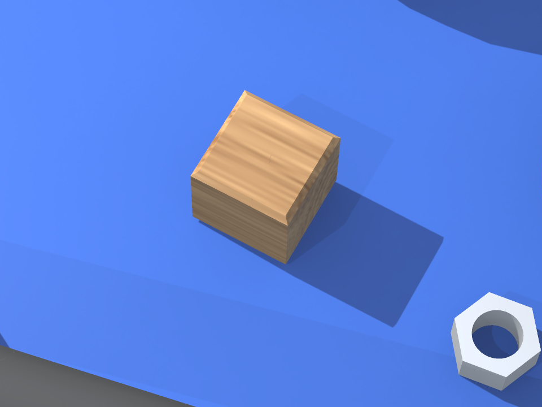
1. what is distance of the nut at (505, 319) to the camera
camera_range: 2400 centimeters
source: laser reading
I think there's been a mix-up: it looks like 50.6 centimeters, not 2400 centimeters.
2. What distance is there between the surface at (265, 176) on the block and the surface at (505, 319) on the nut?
6.9 centimeters
